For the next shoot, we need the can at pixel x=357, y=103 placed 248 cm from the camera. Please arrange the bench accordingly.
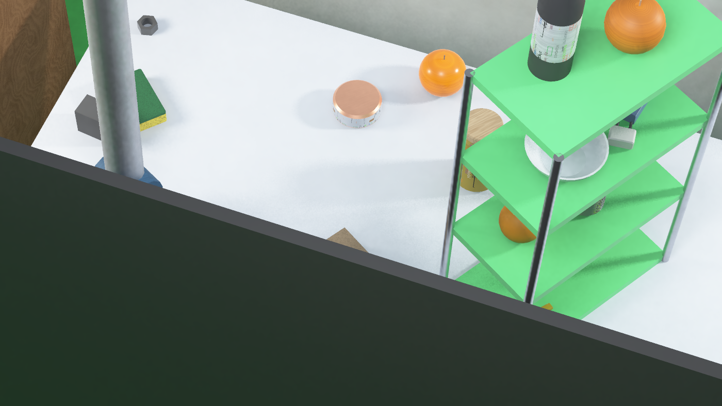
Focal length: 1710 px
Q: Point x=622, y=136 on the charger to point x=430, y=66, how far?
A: 57 cm
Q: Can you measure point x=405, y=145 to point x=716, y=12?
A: 62 cm
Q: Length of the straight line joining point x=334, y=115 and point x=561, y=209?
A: 67 cm
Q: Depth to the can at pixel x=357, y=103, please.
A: 295 cm
